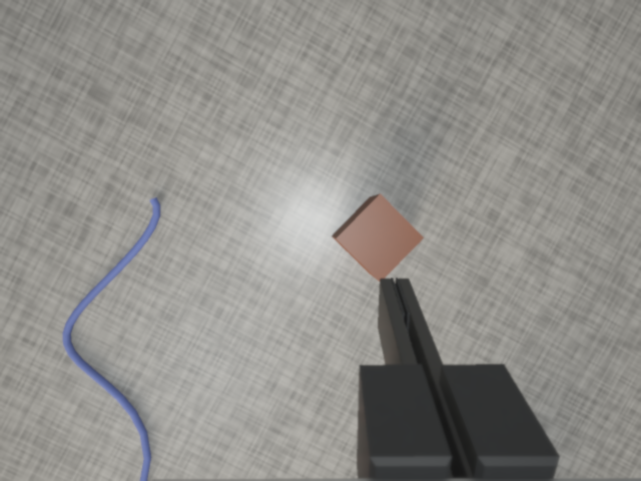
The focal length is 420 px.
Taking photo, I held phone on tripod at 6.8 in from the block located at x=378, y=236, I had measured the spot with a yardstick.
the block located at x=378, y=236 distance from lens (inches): 6.8
